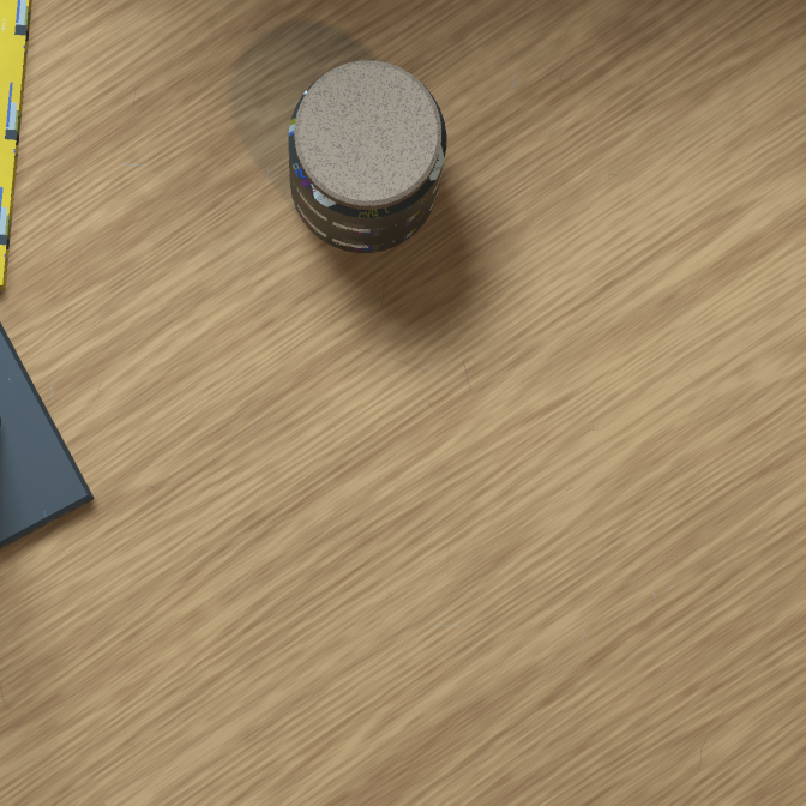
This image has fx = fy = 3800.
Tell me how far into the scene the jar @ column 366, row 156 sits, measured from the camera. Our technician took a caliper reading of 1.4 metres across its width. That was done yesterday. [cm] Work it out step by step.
1.4 metres can't be right, so I'll go by the picture.
Real size ~ 6.9 cm
Edge pixels: (289, 156), (444, 156)
Size in pixels = 444 - 289 = 155 px
Depth = focal length * real size / size in pixels = 3800 * 6.9 / 155 = 169.2 cm
